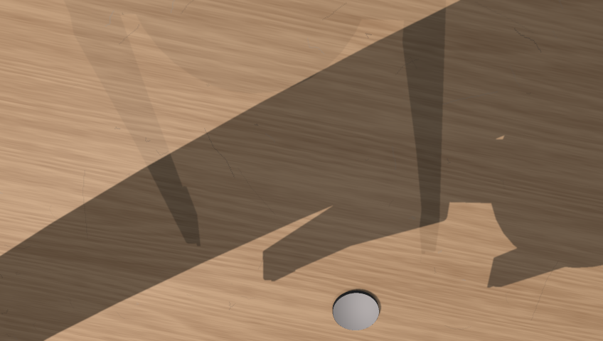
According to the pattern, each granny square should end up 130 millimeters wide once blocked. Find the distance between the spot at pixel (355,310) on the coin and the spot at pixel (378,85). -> Estimated: 106 millimeters.
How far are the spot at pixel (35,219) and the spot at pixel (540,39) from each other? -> ~224 millimeters
